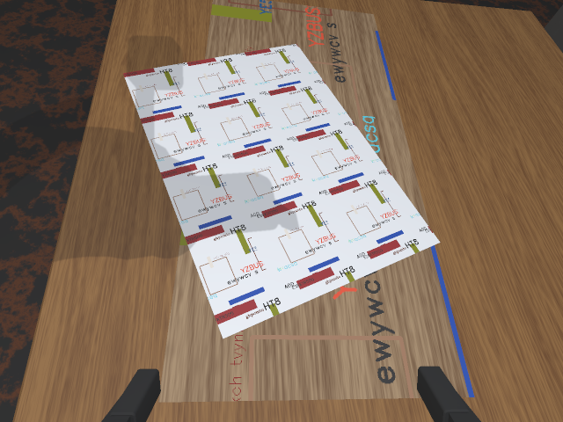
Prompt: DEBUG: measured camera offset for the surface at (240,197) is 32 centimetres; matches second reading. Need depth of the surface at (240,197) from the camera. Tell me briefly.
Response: Depth: 32 centimetres.

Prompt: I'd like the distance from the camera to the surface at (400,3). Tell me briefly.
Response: It's 53.2 centimetres away.

